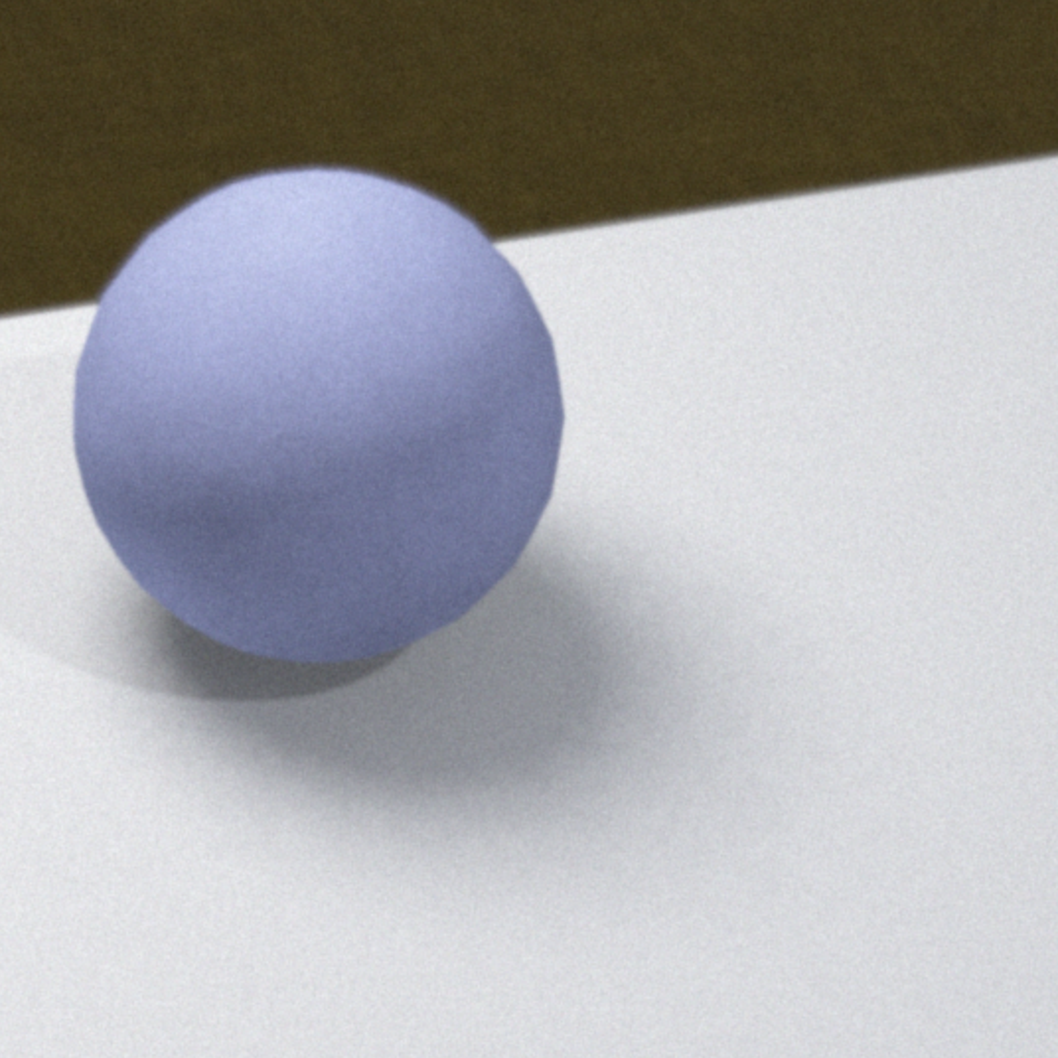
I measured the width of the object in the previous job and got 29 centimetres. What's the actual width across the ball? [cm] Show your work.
Distance from the camera ≈ 50.8 cm
Edge pixels: (74, 416), (563, 416)
Apparent span = 563 - 74 = 489 px
Focal length ≈ 4480 px
Physical span = distance from the camera * apparent span / focal length = 50.8 * 489 / 4480 = 5.5 cm
